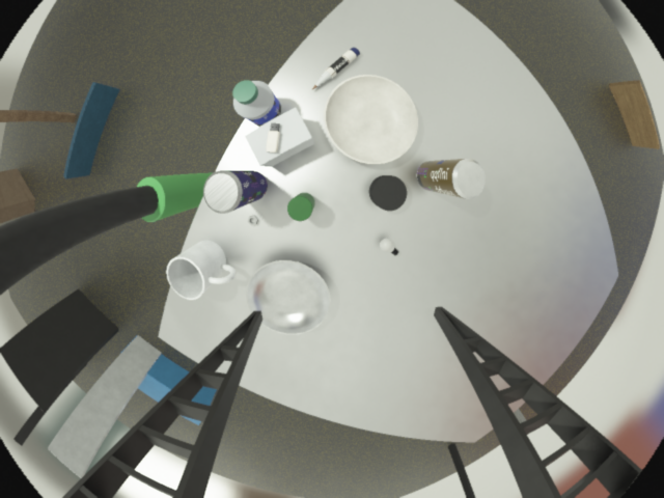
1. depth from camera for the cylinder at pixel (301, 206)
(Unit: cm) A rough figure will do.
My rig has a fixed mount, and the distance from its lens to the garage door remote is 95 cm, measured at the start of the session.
32 cm
